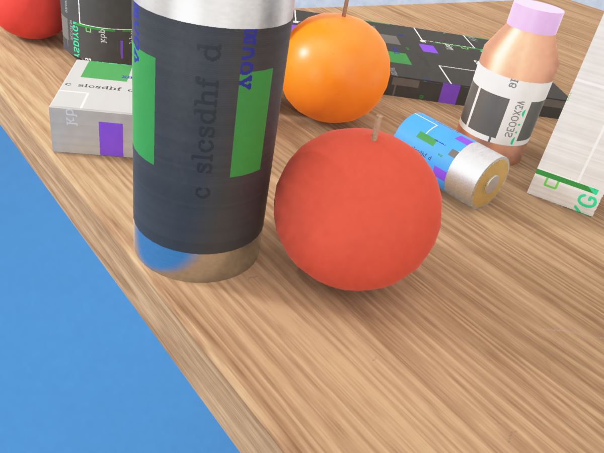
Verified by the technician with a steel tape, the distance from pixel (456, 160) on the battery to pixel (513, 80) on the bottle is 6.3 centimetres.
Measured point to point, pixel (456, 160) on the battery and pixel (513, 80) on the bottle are 6.3 centimetres apart.
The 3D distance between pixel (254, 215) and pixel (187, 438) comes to 77.4 centimetres.
